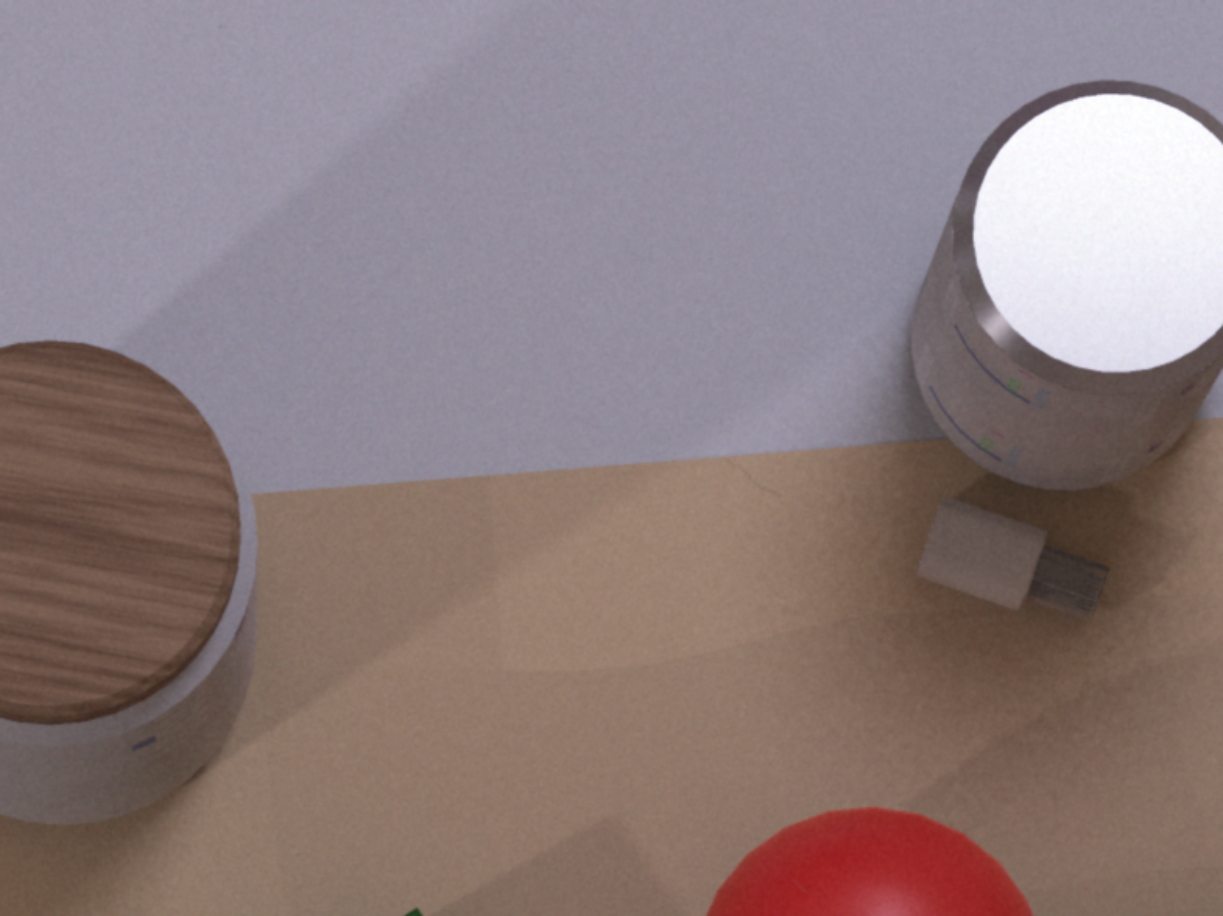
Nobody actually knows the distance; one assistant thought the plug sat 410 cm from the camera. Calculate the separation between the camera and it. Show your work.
Actual size: about 1.8 cm
Opposite edges: (1001, 603), (1028, 525)
Size in pixels = sqrt((1028 - 1001)^2 + (603 - 525)^2) = 83 px
Focal length: about 8790 px
Distance = focal length * actual size / size in pixels = 8790 * 1.8 / 83 = 190.6 cm
